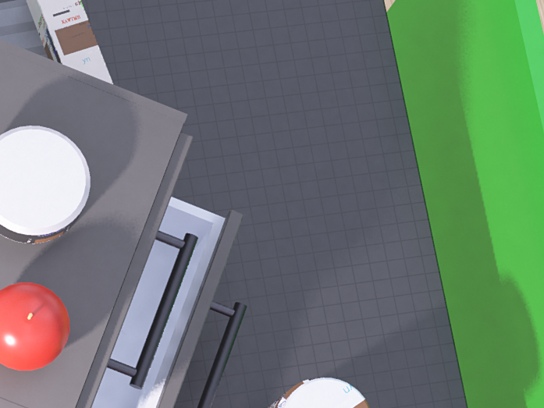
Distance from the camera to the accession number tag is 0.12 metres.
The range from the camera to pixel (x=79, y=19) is 1.93 metres.
